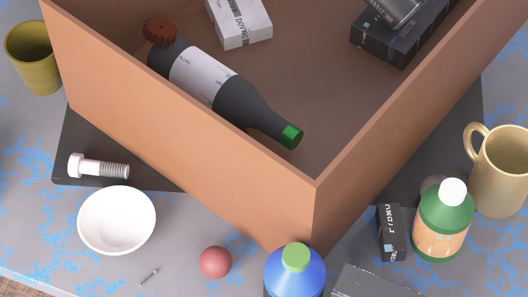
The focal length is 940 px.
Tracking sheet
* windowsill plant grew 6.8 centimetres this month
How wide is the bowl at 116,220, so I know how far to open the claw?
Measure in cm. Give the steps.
Distance from the camera ≈ 114.4 cm
Endpoints: (77, 220), (155, 220)
Size in pixels = 155 - 77 = 78 px
True size = distance from the camera × size in pixels / focal length = 114.4 × 78 / 940 = 9.5 cm
